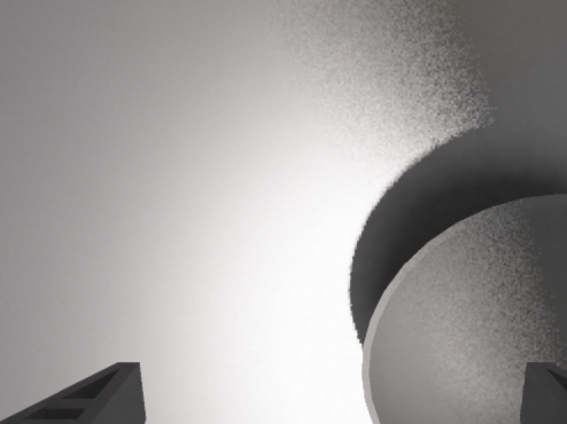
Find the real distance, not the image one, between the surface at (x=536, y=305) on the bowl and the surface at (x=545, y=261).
2 cm
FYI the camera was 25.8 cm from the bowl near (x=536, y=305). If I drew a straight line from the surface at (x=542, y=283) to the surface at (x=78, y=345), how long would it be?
20.1 cm
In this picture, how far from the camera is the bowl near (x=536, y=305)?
25.8 cm
